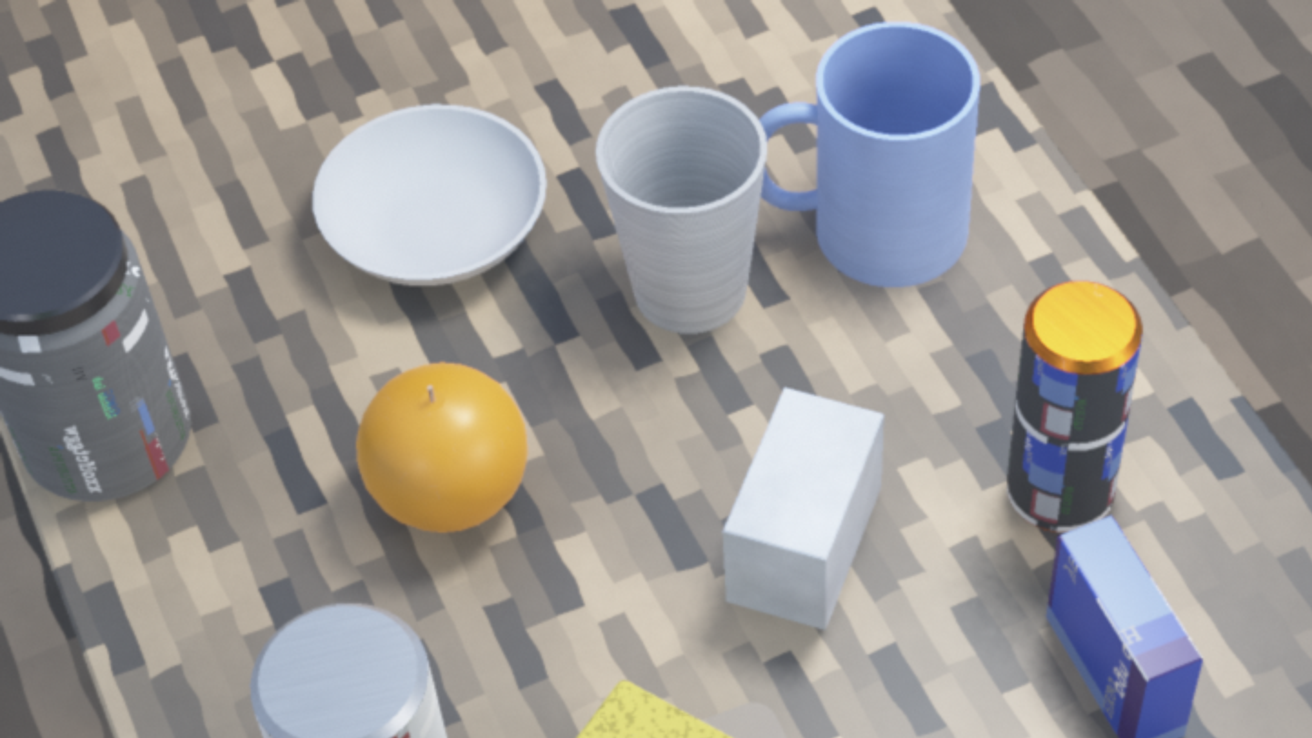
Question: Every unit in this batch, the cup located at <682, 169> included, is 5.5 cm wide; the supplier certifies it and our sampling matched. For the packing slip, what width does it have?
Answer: The stated value is 5.5 cm.

